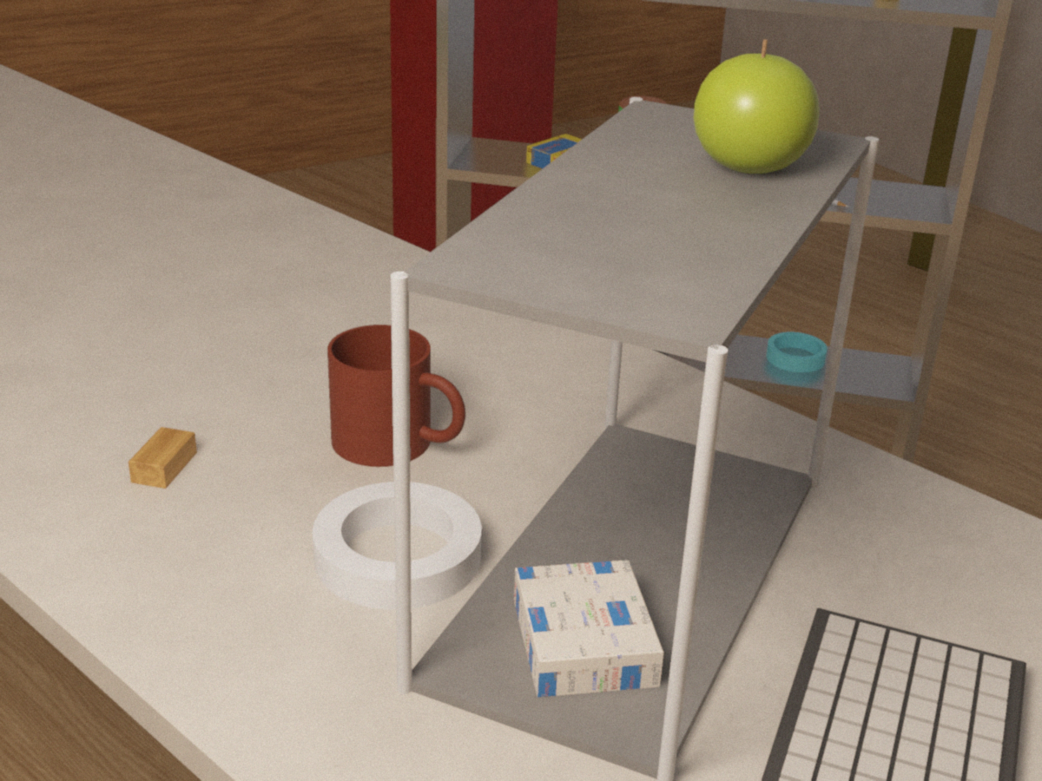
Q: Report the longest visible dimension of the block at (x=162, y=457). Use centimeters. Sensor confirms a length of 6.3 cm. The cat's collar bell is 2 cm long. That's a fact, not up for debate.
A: 6.3
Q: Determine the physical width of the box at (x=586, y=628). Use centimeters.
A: 9.2
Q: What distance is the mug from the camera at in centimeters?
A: 113.5
